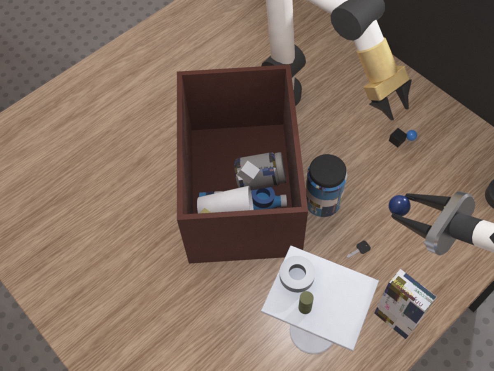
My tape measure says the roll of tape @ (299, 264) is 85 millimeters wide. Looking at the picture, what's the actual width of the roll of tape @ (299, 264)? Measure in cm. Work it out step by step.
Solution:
True size = 8.5 cm, as given
No estimate is needed, so the answer is 8.5 cm.
